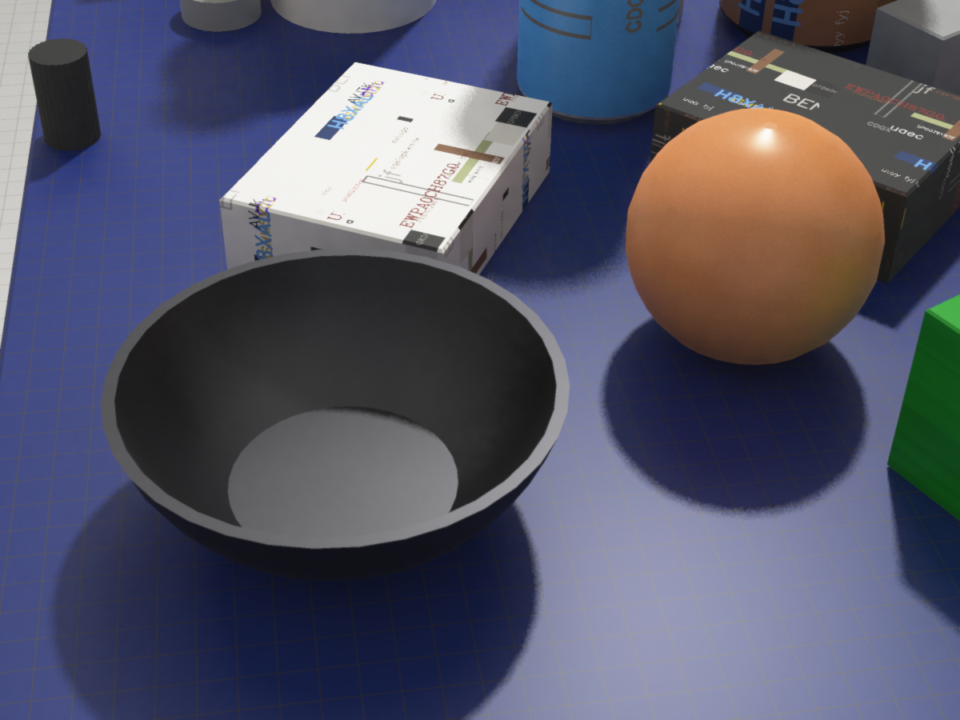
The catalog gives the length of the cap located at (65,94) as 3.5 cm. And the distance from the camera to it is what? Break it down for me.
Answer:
Real size = 3.5 cm, as given
Opposite edges: (55, 39), (73, 150)
Size in pixels = √((73 − 55)² + (150 − 39)²) = 112 px
Focal length ≈ 1510 px
Depth = focal length × real size ÷ size in pixels = 1510 × 3.5 ÷ 112 = 47.2 cm
